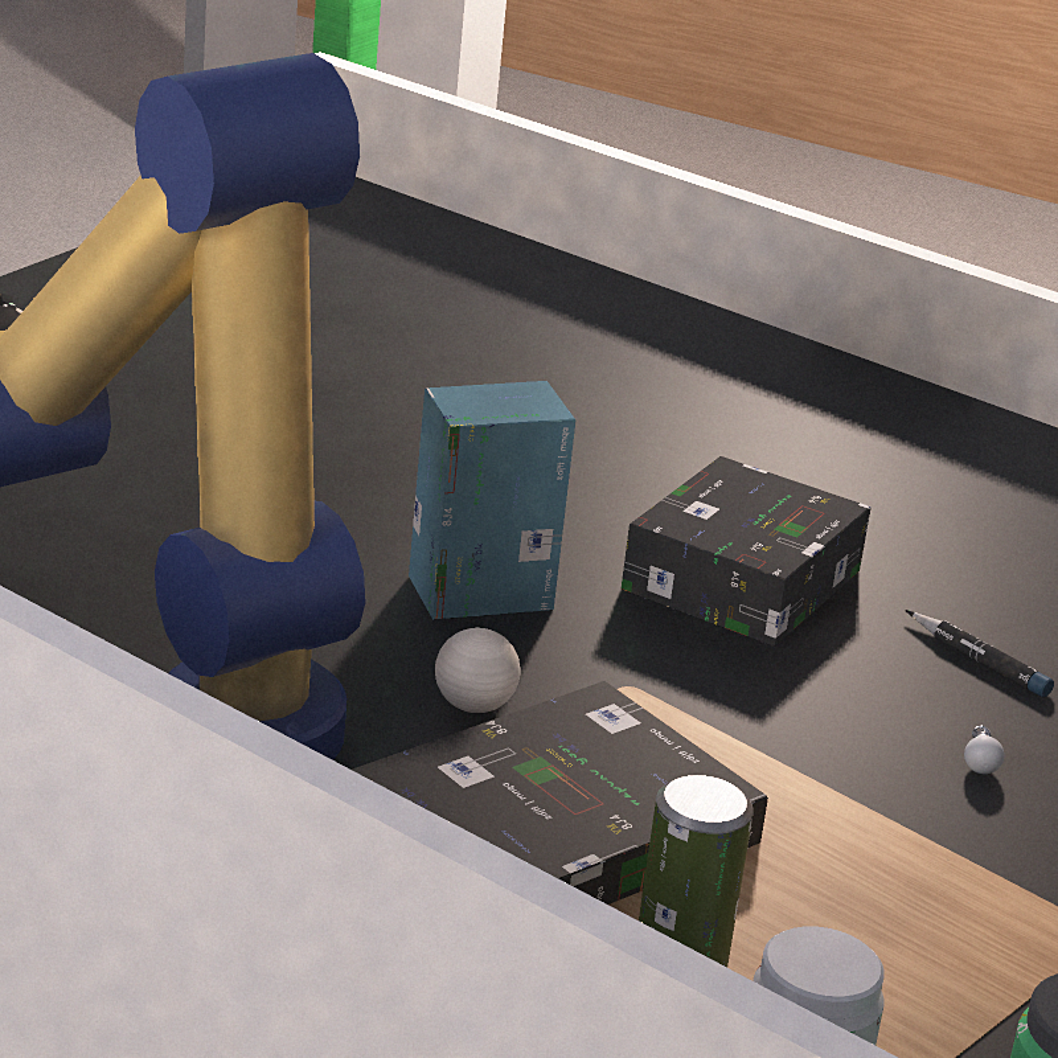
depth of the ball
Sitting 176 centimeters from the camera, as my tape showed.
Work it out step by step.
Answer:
Depth = 176.0 cm, as given
Answer: 176.0 cm
